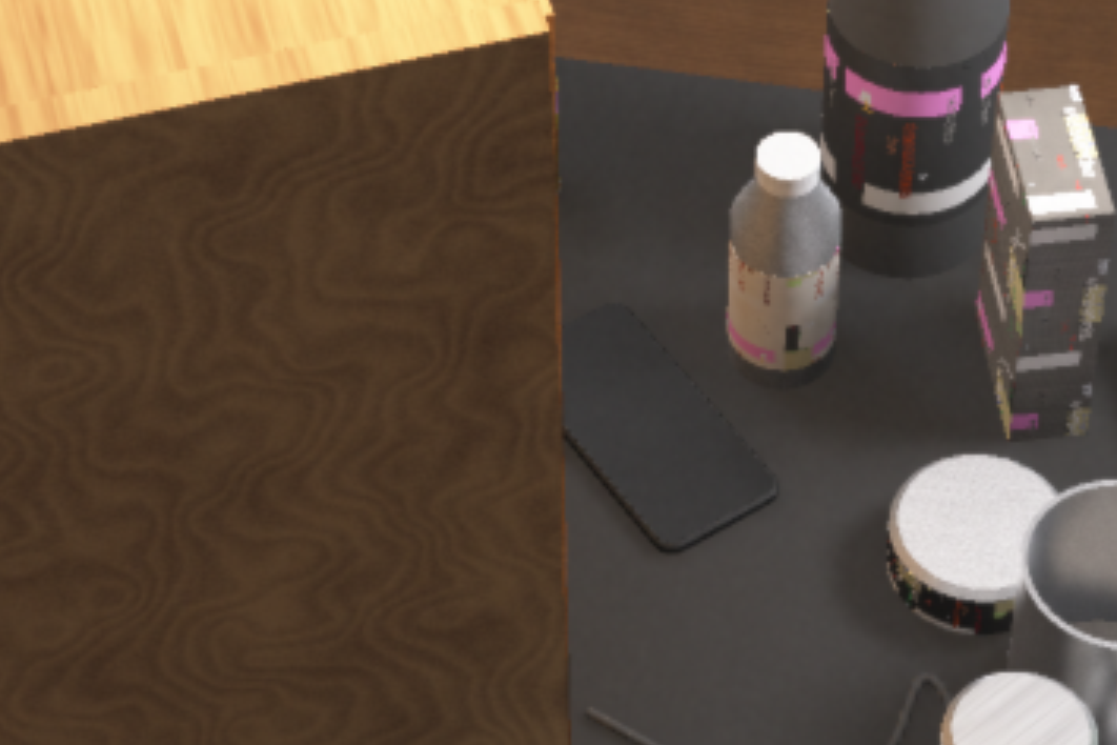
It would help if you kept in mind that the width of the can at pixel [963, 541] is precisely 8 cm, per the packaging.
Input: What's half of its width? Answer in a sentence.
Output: Going by the figure you gave, it's 4 cm.
